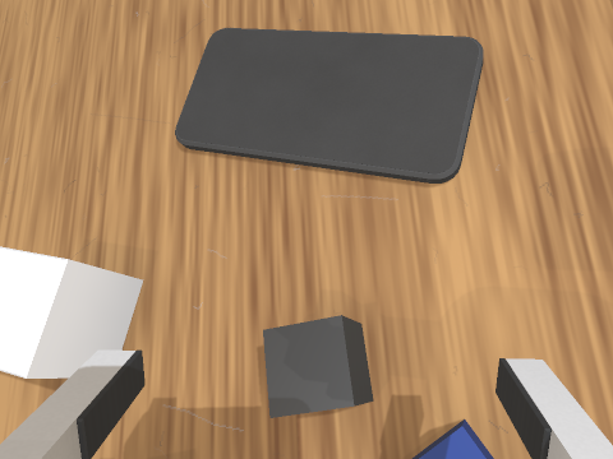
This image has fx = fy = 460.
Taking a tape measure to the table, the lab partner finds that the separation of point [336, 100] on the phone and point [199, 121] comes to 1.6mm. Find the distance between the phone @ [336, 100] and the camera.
~219mm
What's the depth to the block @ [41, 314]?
~190mm
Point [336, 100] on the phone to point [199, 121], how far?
Roughly 73mm. The 1.6mm figure must have the wrong number or unit.
